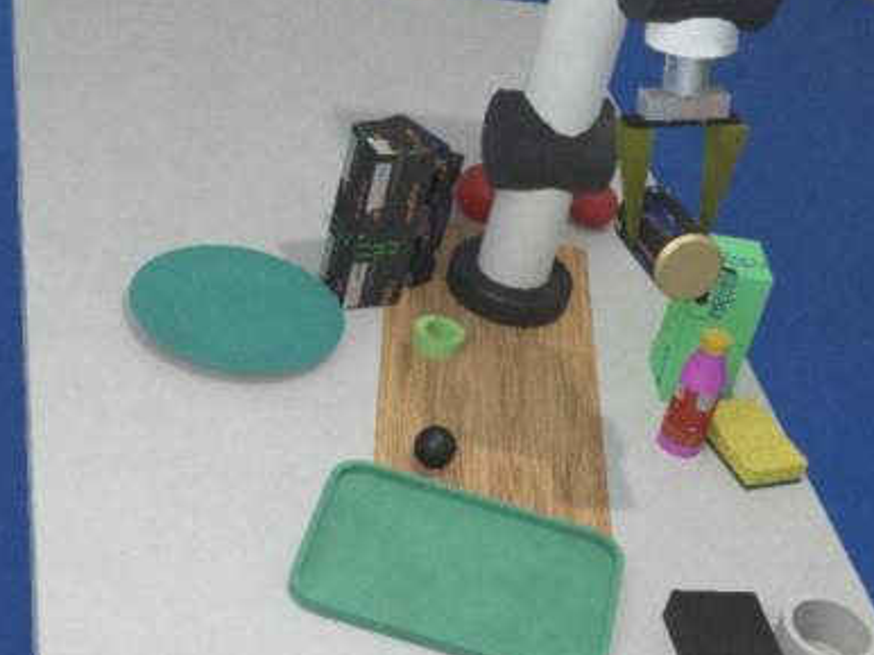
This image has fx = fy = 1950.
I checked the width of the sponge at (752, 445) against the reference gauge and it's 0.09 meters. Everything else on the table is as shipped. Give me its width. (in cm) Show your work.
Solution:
True span = 9.0 cm (as stated)
Answer: 9.0 cm
